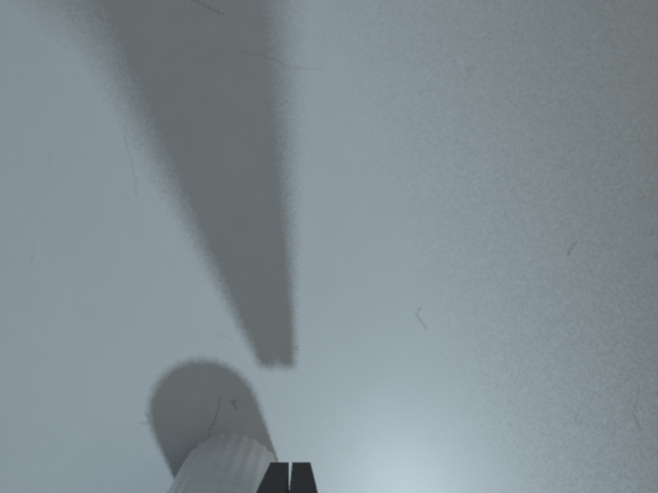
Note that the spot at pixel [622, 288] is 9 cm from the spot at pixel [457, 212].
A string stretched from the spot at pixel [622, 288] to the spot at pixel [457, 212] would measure 9 cm.
